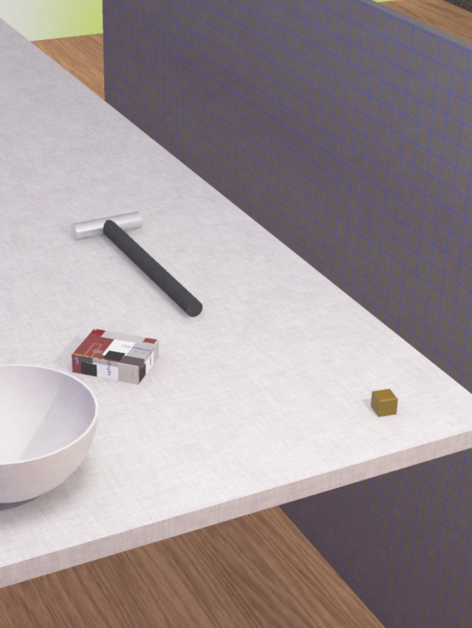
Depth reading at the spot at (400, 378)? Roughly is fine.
1.6 m
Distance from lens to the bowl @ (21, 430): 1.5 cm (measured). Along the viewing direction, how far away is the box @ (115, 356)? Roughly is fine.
1.6 m
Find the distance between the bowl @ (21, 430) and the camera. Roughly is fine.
I think there's been a mix-up: it looks like 1.5 m, not 1.5 cm.
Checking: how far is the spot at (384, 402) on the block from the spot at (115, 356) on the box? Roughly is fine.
0.3 m
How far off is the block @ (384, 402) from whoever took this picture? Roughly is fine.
1.5 m
